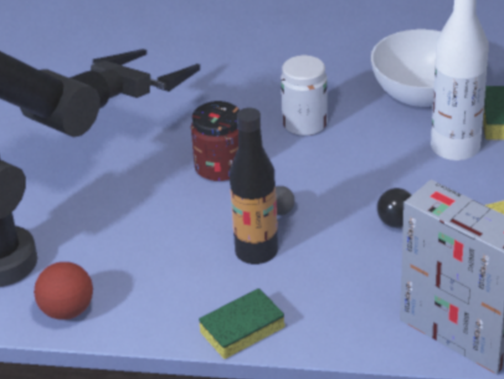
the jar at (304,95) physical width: 0.07 m
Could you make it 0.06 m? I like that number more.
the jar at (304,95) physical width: 0.07 m
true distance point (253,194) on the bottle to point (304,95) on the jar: 0.29 m
